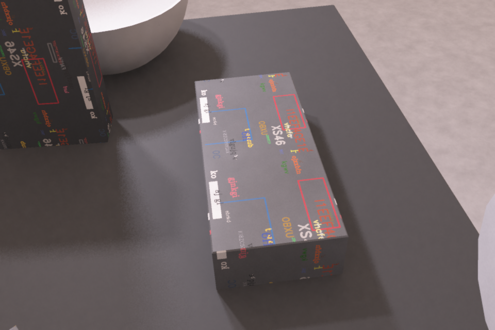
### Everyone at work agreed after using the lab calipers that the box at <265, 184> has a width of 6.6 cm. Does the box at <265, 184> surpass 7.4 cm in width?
no

